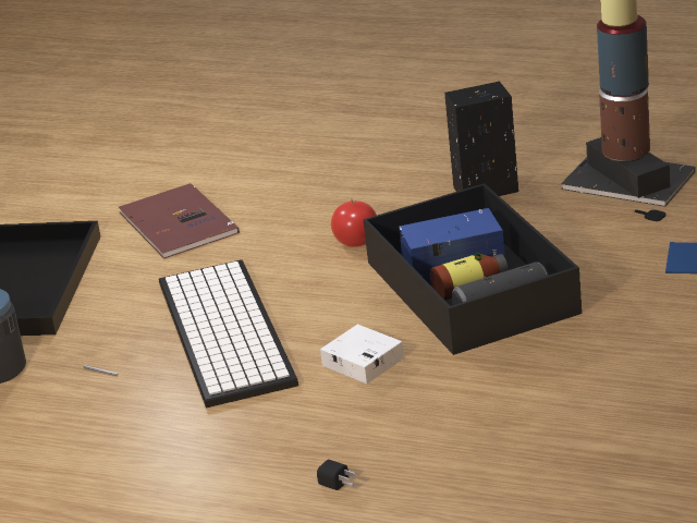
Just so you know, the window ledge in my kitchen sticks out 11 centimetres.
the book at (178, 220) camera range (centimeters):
314
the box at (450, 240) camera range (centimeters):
286
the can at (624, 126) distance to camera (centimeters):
302
